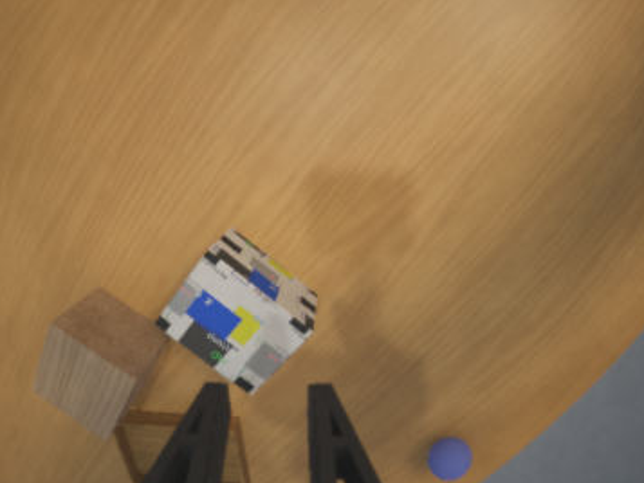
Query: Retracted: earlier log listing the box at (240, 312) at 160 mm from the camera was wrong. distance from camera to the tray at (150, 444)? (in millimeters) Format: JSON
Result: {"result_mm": 271}
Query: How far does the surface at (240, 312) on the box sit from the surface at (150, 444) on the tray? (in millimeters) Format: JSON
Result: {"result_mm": 166}
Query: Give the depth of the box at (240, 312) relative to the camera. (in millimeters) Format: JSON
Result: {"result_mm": 192}
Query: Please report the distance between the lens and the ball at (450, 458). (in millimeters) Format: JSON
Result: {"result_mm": 239}
